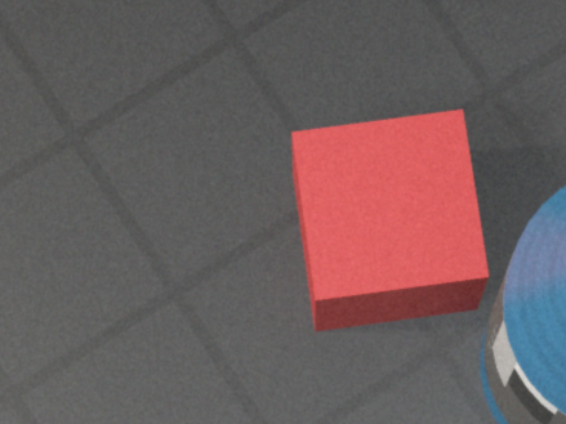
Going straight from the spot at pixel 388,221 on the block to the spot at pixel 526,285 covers 0.062 metres.
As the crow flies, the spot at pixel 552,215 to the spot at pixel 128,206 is 0.129 metres.
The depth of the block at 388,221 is 0.552 metres.
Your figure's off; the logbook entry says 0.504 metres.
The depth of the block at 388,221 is 0.504 metres.
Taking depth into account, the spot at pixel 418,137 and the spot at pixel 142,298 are 0.072 metres apart.
